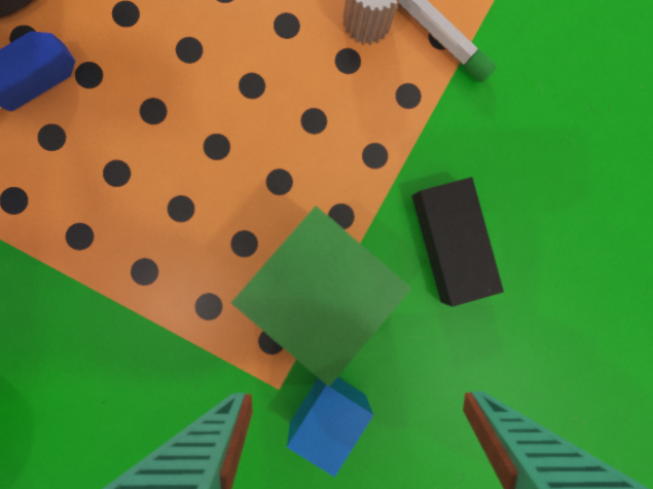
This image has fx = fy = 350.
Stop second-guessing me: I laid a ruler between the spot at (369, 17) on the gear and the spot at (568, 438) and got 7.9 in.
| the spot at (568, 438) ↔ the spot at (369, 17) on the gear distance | 7.9 in |
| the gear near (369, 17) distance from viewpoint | 5.4 in |
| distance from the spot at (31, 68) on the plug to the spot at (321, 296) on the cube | 5.7 in |
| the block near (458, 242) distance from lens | 5.7 in |
